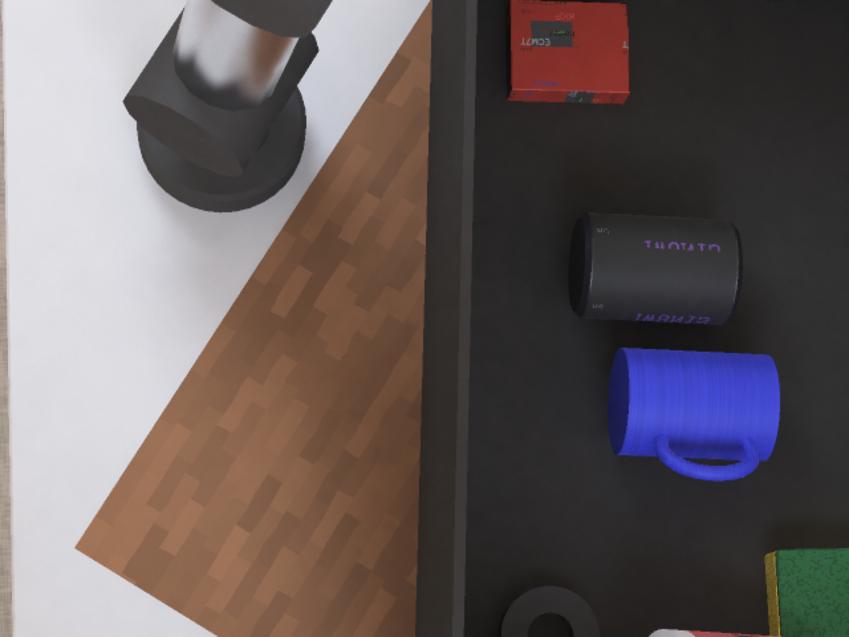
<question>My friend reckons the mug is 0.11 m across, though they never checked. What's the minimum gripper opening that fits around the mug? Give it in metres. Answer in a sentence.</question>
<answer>The mug has a width of 0.12 m.</answer>
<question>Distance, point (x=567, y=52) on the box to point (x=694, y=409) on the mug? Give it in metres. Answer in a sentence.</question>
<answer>Measured point to point, point (x=567, y=52) on the box and point (x=694, y=409) on the mug are 0.28 m apart.</answer>
